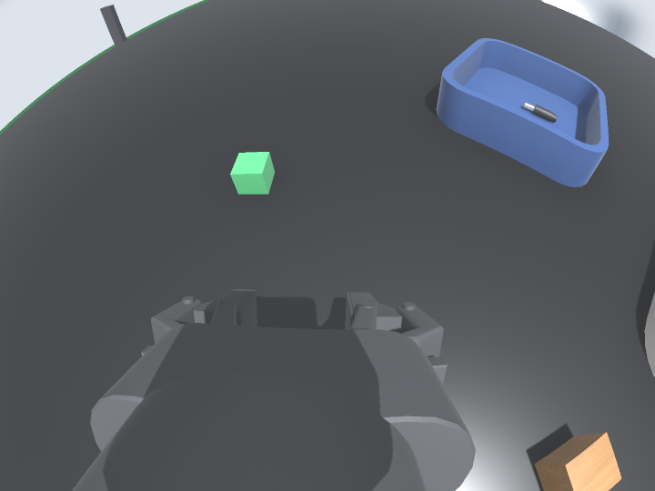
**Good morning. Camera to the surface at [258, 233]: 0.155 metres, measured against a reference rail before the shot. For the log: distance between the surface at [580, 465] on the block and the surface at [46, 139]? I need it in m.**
0.486

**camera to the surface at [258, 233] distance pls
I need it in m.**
0.155

